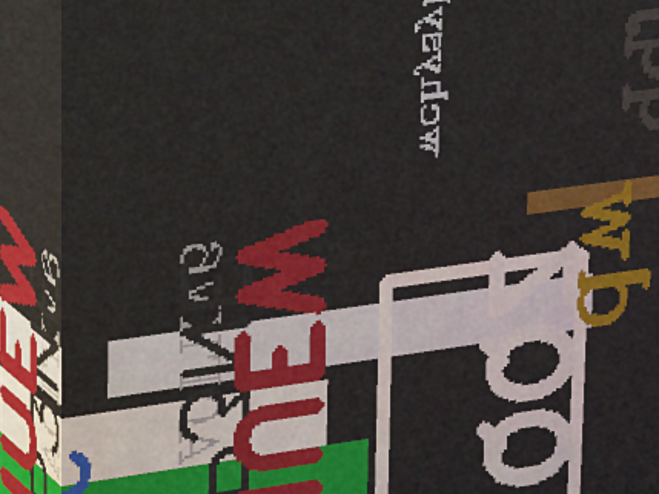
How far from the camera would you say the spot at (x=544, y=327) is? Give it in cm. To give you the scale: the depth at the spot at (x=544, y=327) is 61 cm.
61 cm
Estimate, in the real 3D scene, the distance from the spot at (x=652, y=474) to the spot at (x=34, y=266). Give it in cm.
around 10 cm
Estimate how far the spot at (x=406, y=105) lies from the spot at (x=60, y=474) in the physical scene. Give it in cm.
around 7 cm
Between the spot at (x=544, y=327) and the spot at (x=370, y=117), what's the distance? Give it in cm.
around 4 cm
